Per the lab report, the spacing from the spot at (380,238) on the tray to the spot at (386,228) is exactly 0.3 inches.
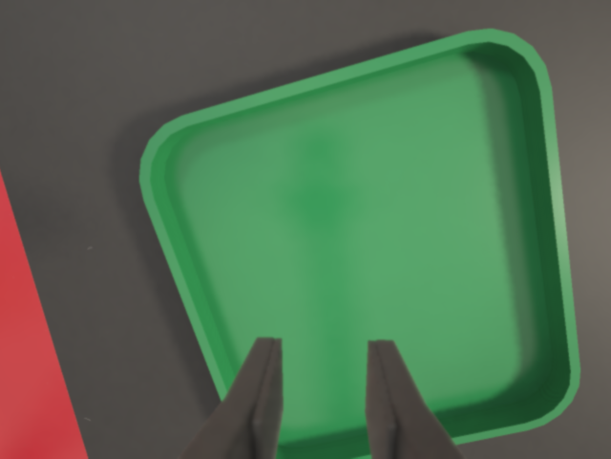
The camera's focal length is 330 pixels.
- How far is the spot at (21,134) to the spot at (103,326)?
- 5.2 inches
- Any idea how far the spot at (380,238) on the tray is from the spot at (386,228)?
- It's 0.3 inches.
